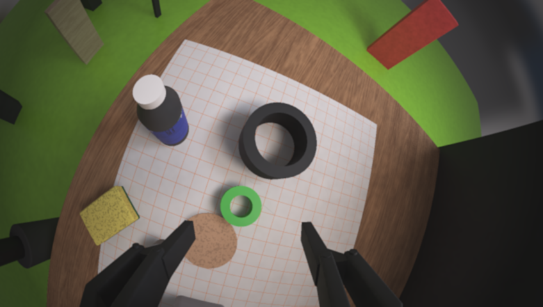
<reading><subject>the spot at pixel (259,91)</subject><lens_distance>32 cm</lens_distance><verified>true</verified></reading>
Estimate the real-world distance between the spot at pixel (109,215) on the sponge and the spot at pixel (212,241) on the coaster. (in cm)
15.4 cm.
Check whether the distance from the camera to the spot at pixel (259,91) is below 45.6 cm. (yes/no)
Yes.
